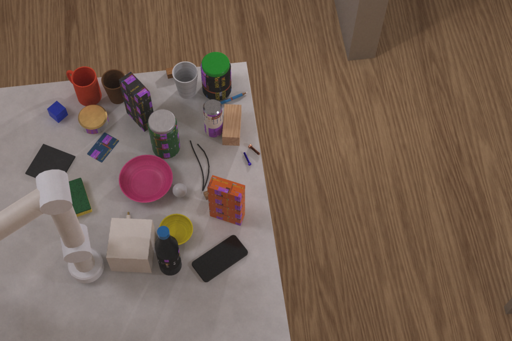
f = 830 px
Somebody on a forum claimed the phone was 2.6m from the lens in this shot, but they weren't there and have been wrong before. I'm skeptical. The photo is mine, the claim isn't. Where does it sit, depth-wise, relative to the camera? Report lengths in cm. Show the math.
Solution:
Real span ≈ 14.5 cm
Endpoints: (197, 273), (241, 243)
Apparent span = sqrt((241 - 197)^2 + (273 - 243)^2) = 53 px
Distance from the camera = focal length * real span / apparent span = 830 * 14.5 / 53 = 227.1 cm
